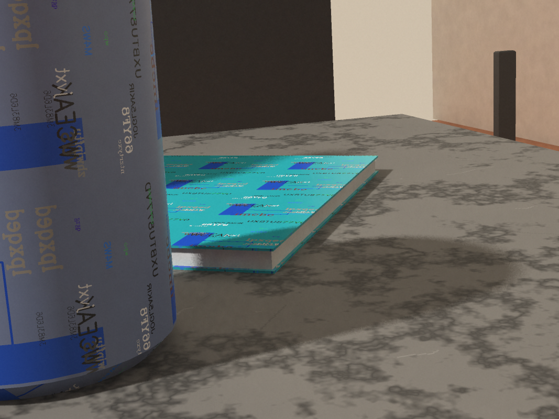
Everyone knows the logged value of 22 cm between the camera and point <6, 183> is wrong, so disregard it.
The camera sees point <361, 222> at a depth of 42 cm.
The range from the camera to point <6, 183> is 23 cm.
